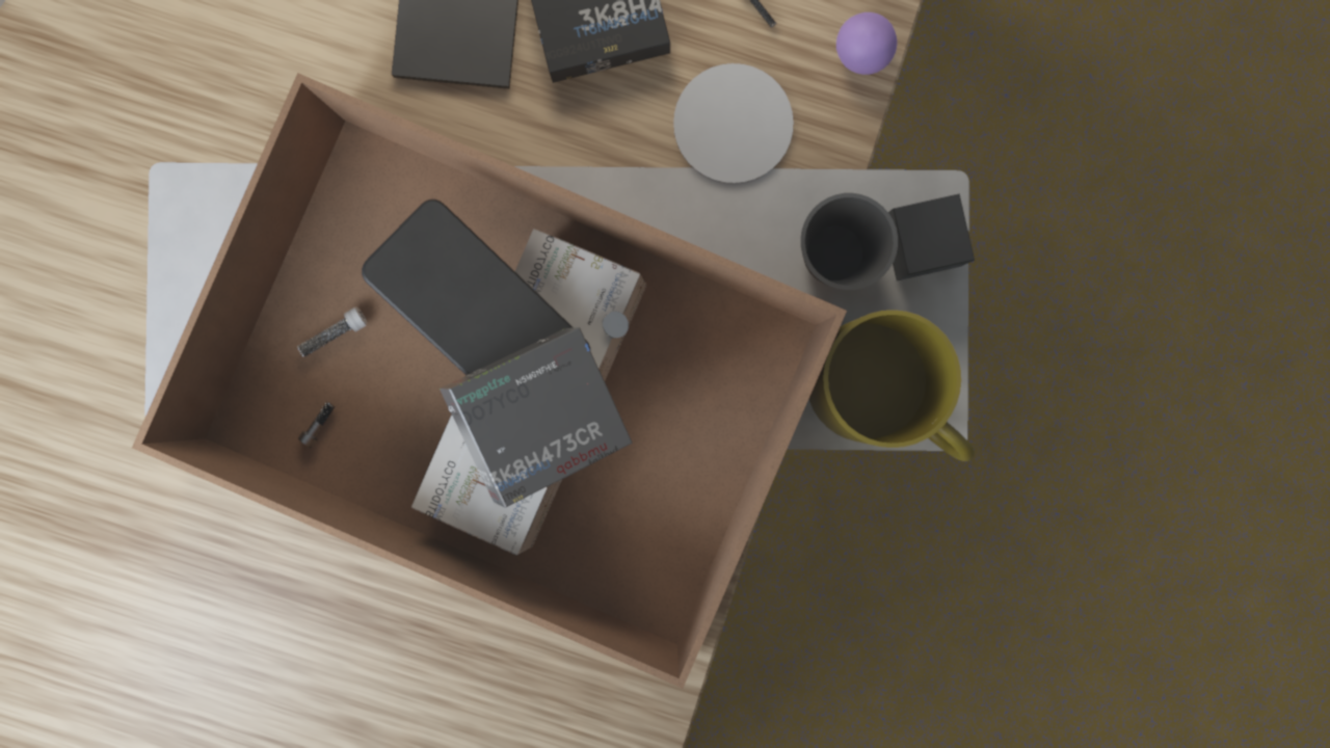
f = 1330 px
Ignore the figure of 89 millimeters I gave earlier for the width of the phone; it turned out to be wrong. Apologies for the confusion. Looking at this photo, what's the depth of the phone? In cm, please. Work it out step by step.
Real size ≈ 7.1 cm
Endpoints: (426, 338), (501, 259)
Size in the image = sqrt((501 - 426)^2 + (338 - 259)^2) = 109 px
Distance = focal length * real size / size in the image = 1330 * 7.1 / 109 = 86.6 cm
